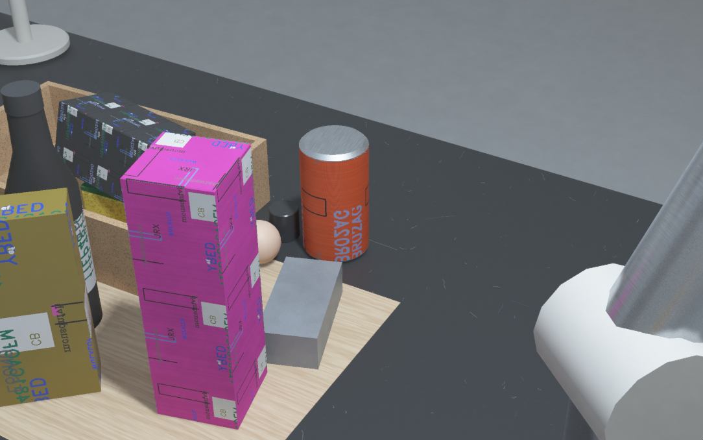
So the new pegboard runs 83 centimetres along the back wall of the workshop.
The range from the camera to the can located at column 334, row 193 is 92.4 centimetres.
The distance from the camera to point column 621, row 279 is 57.7 centimetres.
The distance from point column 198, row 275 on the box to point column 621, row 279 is 29.8 centimetres.
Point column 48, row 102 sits 115 centimetres from the camera.
